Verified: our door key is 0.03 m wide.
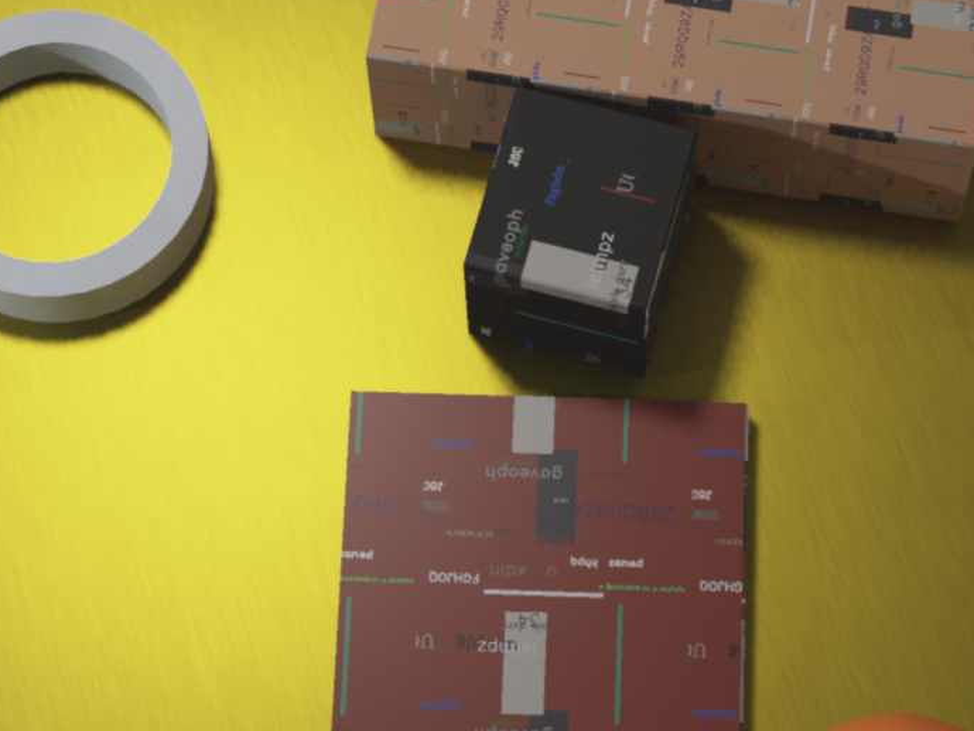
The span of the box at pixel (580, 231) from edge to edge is 0.06 m.
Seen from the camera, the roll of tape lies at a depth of 1.28 m.
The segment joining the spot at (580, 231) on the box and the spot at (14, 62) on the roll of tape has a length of 0.21 m.
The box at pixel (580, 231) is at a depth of 1.2 m.
